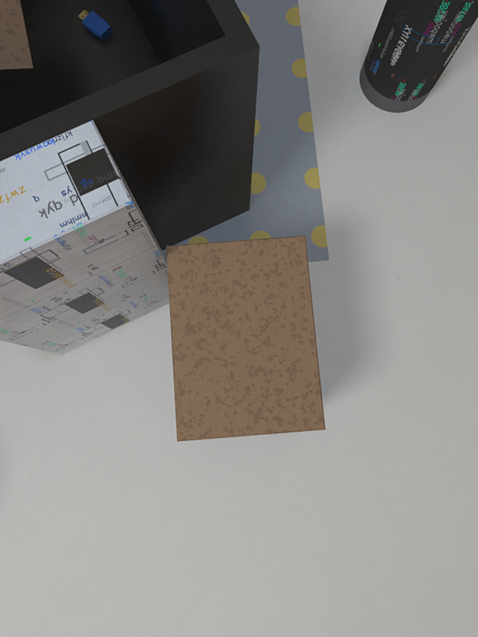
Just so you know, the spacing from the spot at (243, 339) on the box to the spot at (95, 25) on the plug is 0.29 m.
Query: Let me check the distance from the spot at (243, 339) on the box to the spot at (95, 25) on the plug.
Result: 0.29 m
